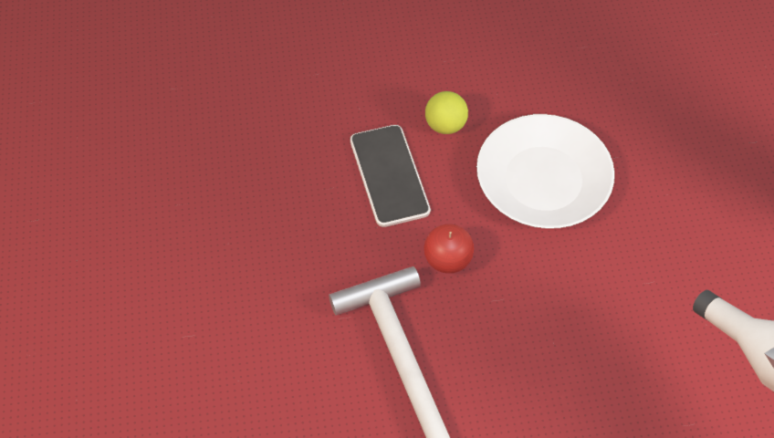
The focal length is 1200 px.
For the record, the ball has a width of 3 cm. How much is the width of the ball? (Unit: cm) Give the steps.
Real size: about 3.0 cm (your figure)
There's nothing to calculate: the width is 3.0 cm.
